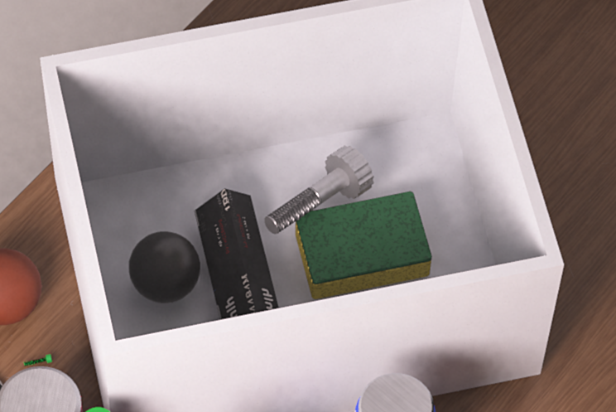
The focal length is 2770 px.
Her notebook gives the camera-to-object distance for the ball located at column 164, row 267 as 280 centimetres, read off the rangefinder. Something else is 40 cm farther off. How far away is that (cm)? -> 320 cm.
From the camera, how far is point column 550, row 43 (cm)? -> About 302 cm.
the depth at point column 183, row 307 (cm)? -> About 286 cm.
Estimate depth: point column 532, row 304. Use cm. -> About 268 cm.
